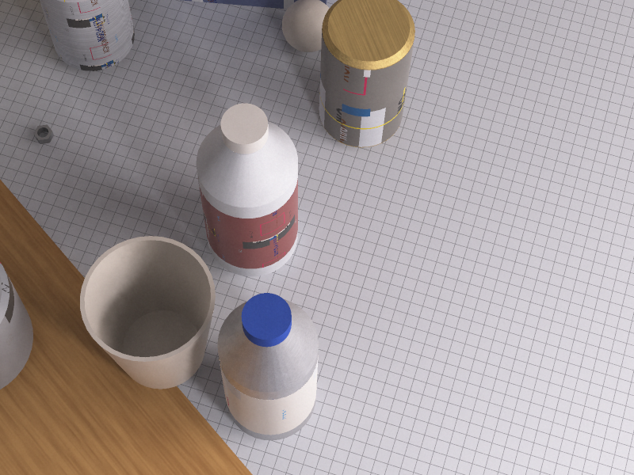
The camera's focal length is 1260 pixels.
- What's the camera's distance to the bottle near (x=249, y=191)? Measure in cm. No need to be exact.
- That's 83 cm.
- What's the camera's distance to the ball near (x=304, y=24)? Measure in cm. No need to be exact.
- That's 99 cm.
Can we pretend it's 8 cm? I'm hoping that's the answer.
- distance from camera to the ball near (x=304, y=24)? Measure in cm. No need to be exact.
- The depth is 99 cm.
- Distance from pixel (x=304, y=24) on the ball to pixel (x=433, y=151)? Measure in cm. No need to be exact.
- Close to 14 cm.
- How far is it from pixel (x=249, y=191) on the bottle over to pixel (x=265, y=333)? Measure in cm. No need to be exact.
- roughly 12 cm
